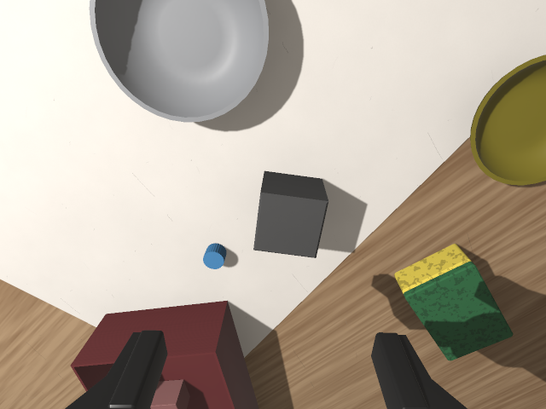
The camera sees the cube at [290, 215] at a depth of 21.2 cm.
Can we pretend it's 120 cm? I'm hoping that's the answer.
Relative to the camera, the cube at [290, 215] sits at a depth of 21.2 cm.
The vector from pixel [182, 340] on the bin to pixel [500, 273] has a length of 27.4 cm.
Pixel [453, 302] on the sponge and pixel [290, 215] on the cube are 15.3 cm apart.
